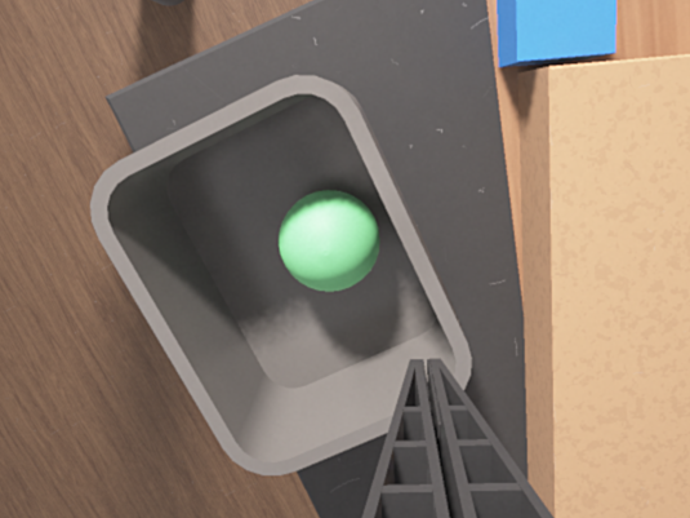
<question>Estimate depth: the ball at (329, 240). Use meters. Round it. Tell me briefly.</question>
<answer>The ball at (329, 240) sits about 0.22m away.</answer>
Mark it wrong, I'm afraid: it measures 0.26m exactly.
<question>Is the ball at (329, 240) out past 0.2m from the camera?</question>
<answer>Yes.</answer>
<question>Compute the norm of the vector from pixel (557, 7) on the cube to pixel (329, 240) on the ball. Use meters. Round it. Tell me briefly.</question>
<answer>I get 0.13m.</answer>
